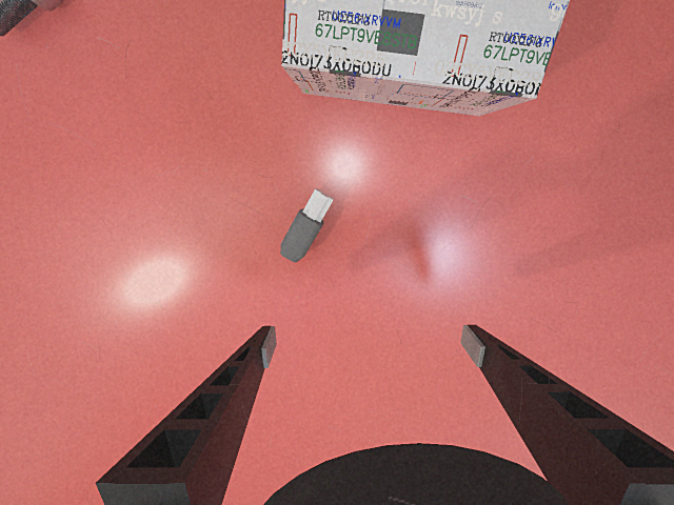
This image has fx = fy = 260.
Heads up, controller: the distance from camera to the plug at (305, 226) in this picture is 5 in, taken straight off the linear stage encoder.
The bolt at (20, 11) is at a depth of 4 in.
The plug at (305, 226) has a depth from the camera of 5 in.
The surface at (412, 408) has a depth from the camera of 7 in.
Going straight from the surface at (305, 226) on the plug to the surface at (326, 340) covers 3 in.
